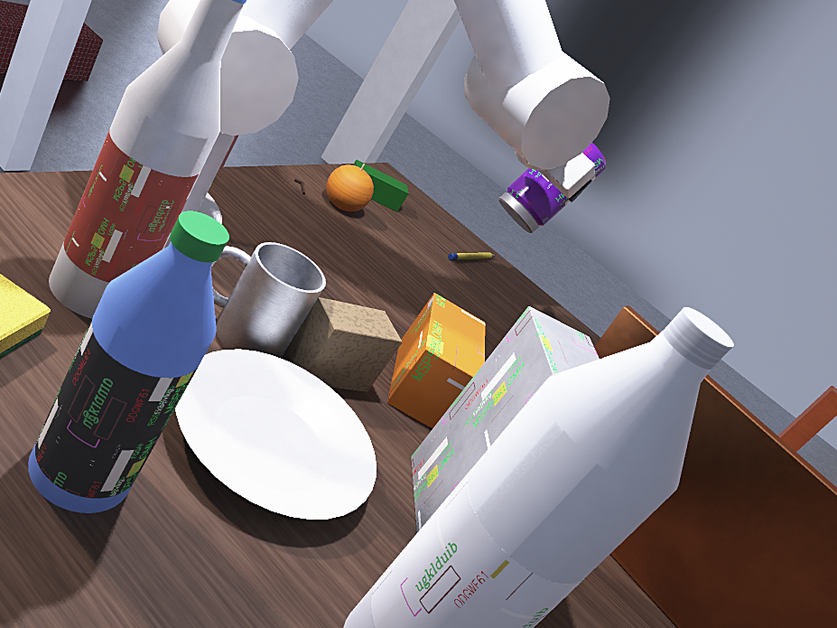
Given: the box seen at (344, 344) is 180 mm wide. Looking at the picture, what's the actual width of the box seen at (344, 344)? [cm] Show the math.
True span = 18.0 cm (from the question)
There's nothing to calculate: the width is 18.0 cm.
